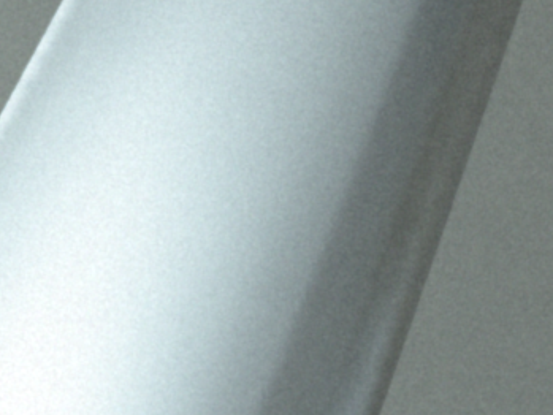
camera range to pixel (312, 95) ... 0.543 m
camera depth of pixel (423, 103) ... 0.566 m
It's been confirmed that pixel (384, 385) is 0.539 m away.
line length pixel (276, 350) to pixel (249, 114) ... 0.044 m
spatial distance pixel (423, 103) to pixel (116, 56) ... 0.049 m
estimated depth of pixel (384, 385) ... 0.539 m
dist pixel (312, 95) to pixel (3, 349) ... 0.078 m
